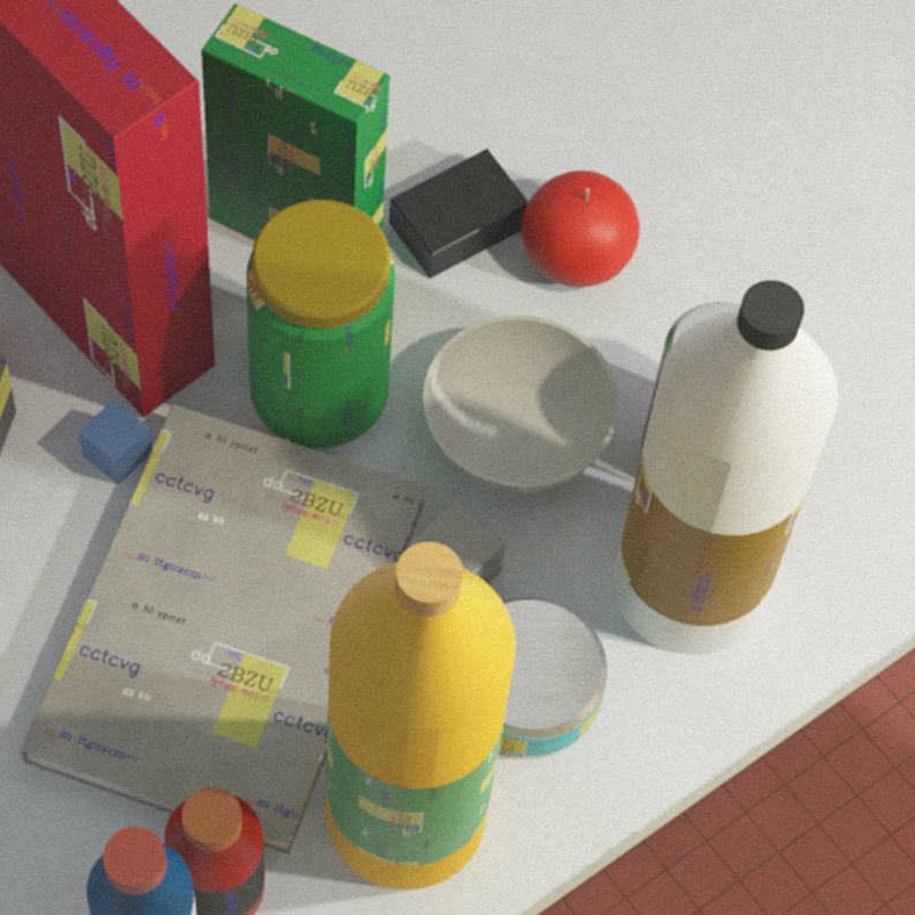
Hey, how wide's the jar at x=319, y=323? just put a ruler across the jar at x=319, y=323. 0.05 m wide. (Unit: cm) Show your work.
Real span = 5.0 cm (from the question)
No estimate is needed, so the answer is 5.0 cm.
